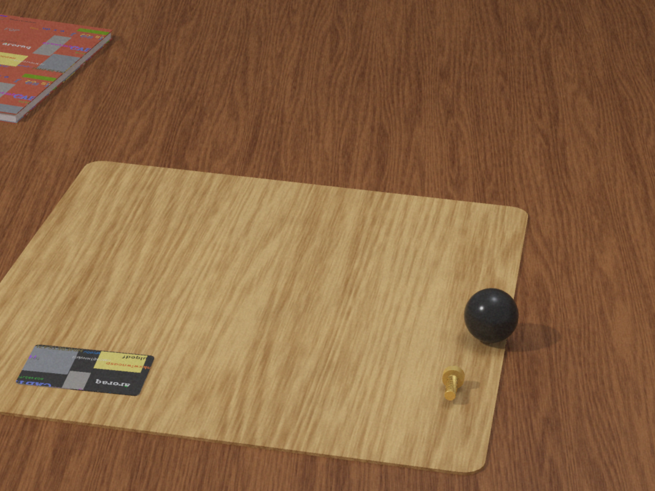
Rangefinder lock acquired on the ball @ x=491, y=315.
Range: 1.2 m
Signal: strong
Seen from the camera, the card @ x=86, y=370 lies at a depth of 1.17 m.
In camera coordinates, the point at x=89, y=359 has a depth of 1.18 m.
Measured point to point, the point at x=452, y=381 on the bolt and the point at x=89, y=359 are 0.24 m apart.
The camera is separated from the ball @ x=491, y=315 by 1.2 m.
